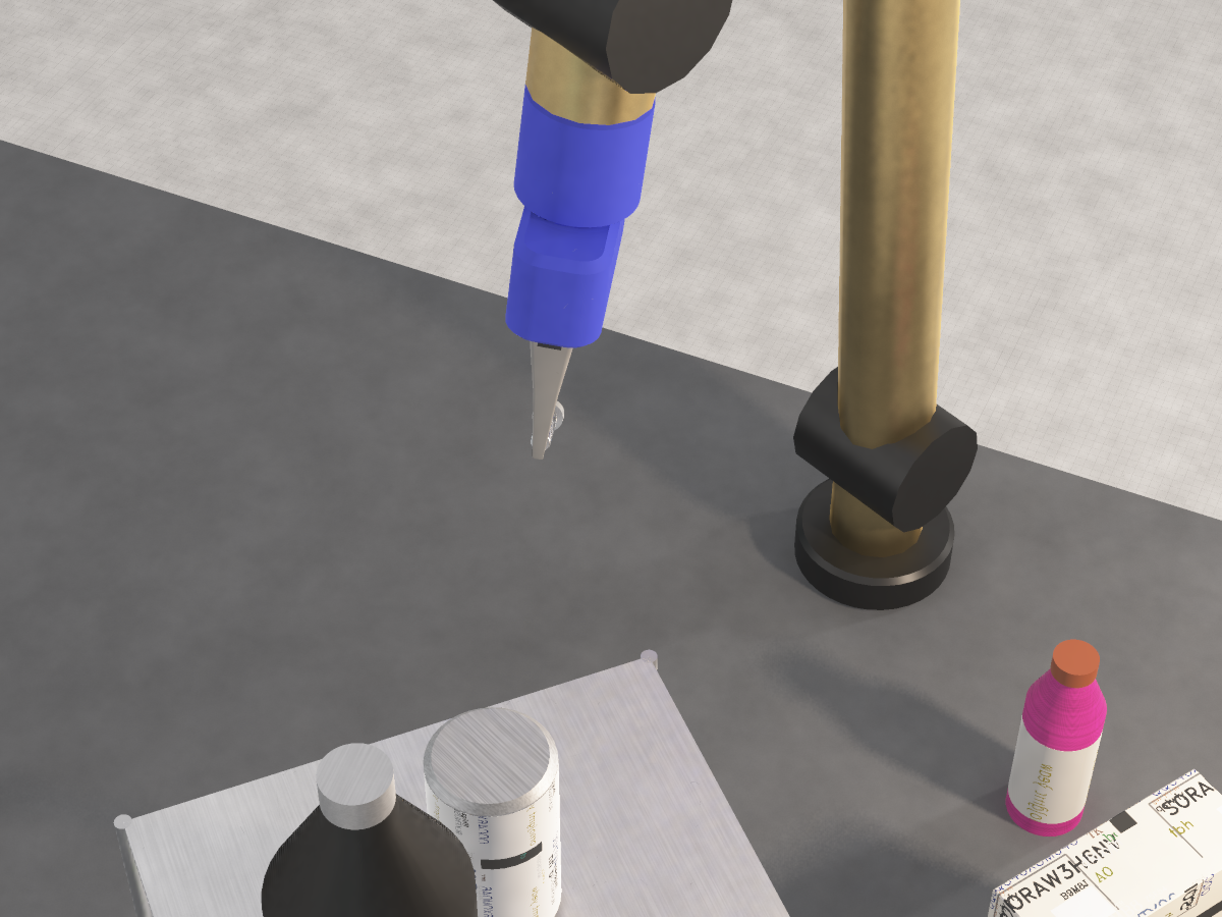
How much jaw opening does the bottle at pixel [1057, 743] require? roughly 51 millimetres
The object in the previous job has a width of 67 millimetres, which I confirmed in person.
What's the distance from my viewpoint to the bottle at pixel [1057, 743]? roughly 1588 millimetres
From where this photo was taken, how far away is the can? roughly 1163 millimetres
